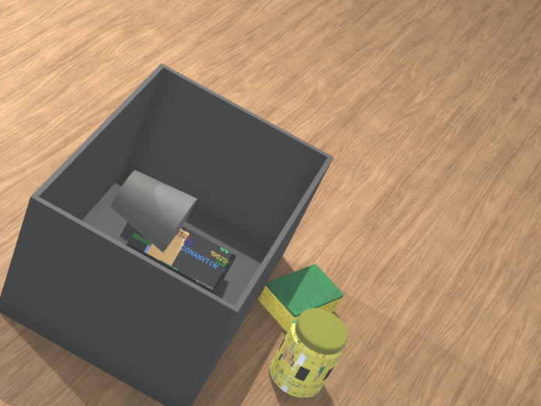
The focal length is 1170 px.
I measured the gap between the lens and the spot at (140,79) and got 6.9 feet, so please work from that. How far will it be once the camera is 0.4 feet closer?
6.5 feet
